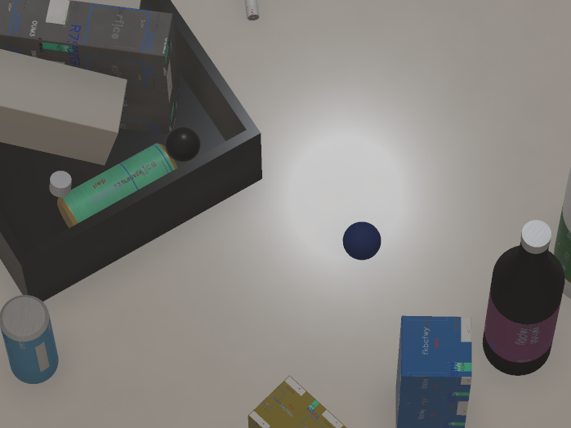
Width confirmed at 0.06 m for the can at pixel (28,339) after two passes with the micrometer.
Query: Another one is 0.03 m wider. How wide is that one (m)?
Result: 0.09 m
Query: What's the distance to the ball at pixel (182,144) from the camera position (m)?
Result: 3.66 m
